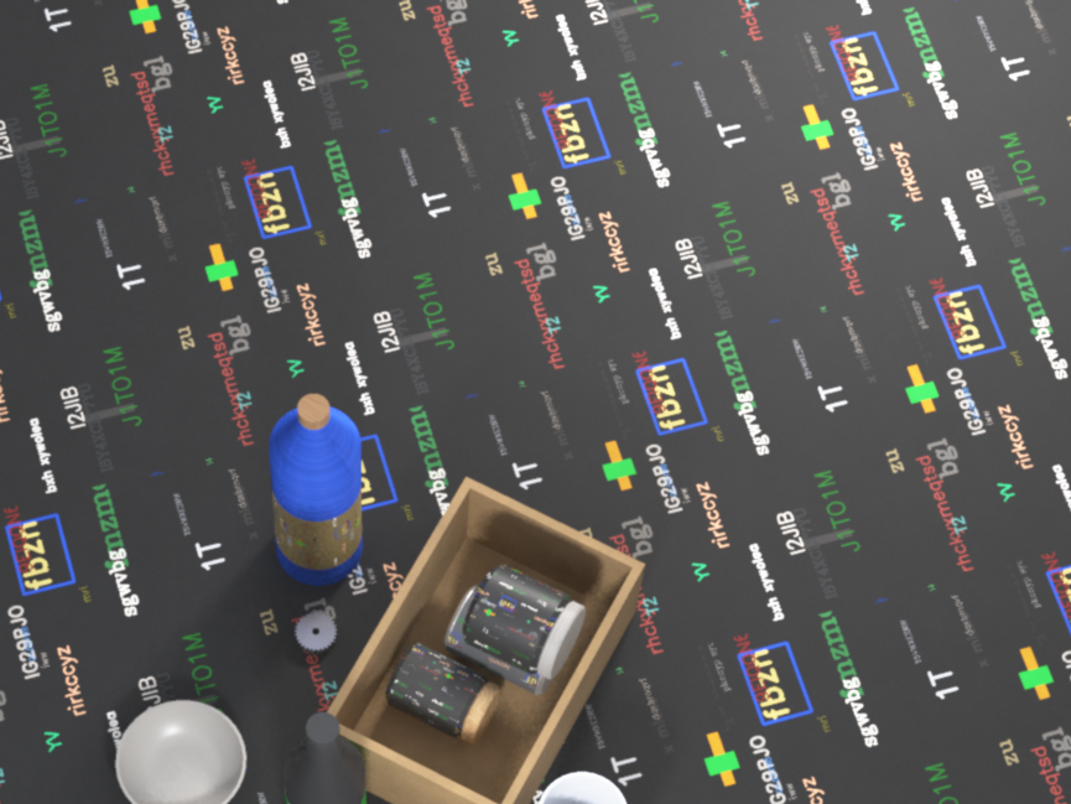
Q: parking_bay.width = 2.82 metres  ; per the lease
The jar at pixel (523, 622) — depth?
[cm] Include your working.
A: True size ≈ 10.6 cm
Edges: (473, 598), (572, 645)
Apparent size = sqrt((572 - 473)^2 + (645 - 598)^2) = 110 px
Focal length ≈ 2900 px
Distance = focal length * true size / apparent size = 2900 * 10.6 / 110 = 279.5 cm
